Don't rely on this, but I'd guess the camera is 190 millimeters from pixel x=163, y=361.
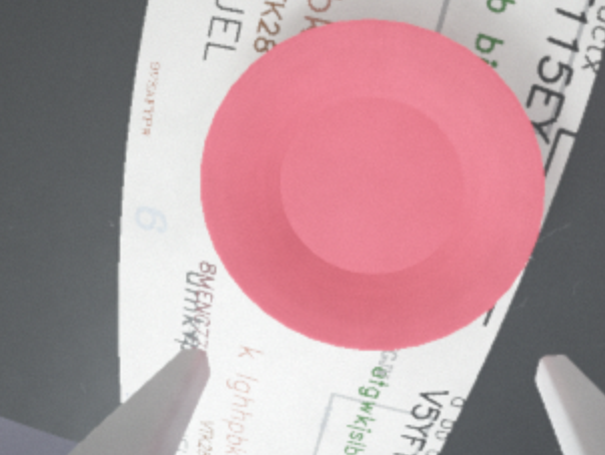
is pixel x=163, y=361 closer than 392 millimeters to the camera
Yes.
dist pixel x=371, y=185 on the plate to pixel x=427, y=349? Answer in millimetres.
94 millimeters.
